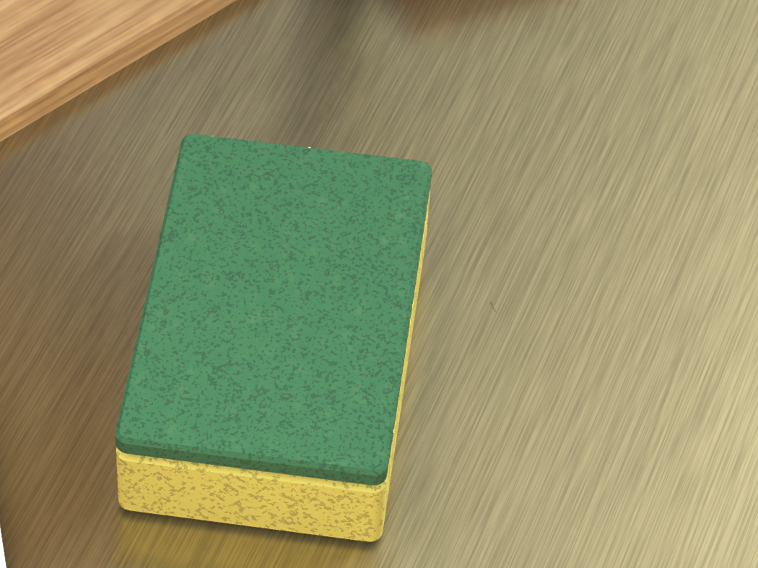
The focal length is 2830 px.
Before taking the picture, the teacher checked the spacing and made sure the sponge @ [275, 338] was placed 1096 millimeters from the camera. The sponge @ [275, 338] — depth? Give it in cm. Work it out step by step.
Depth ≈ 109.6 cm (from the question)
So the depth is 109.6 cm.
